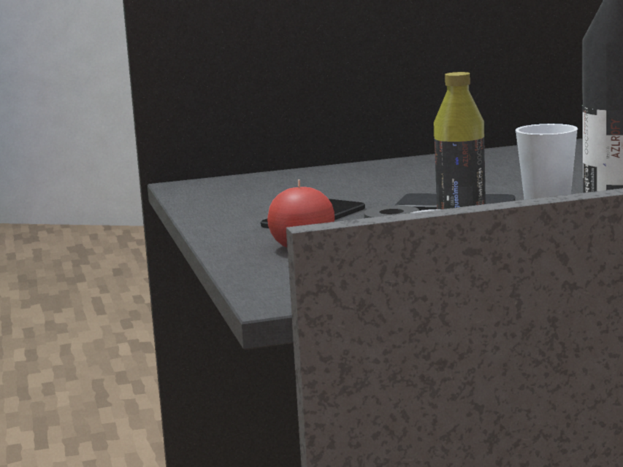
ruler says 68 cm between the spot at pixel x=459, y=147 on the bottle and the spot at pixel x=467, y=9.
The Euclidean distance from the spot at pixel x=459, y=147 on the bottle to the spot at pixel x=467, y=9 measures 68 cm.
